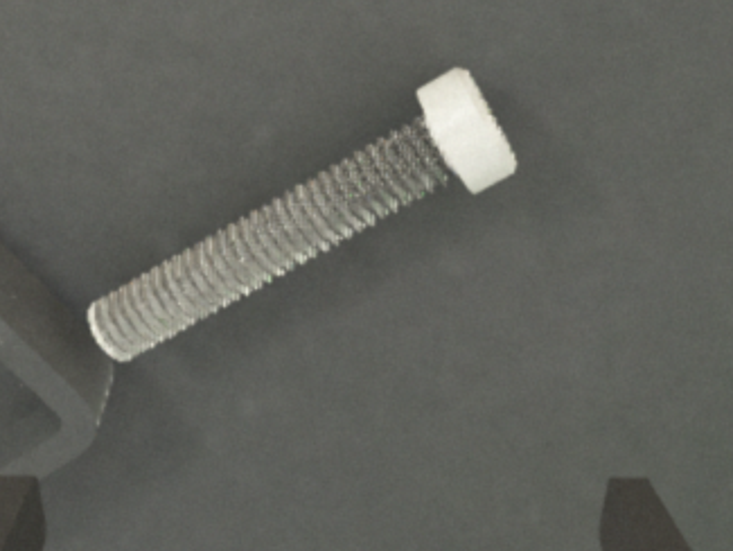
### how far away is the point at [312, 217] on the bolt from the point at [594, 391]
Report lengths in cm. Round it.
9 cm.

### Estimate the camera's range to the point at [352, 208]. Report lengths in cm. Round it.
21 cm.

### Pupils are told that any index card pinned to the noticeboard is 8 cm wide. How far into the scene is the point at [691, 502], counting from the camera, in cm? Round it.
28 cm.

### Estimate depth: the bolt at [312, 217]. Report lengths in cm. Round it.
21 cm.

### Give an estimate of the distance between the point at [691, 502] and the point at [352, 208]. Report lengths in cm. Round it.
14 cm.

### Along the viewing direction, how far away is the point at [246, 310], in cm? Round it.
24 cm.

